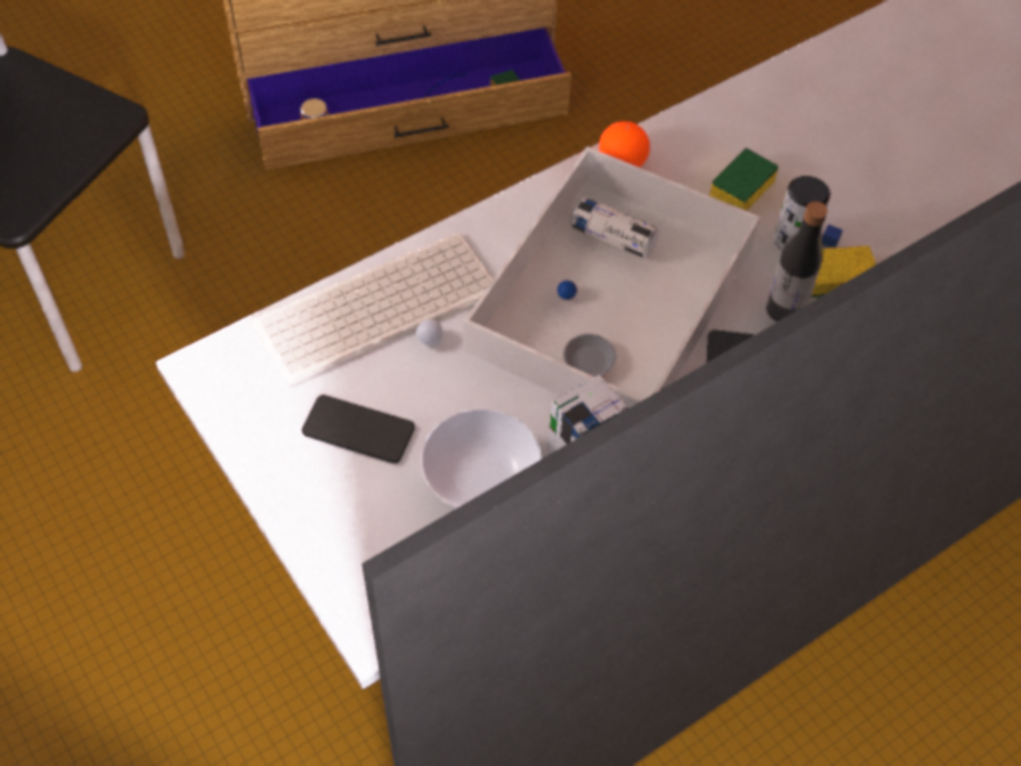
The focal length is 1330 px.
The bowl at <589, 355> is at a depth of 1.99 metres.
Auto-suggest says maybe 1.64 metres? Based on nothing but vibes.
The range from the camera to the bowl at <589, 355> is 1.99 metres.
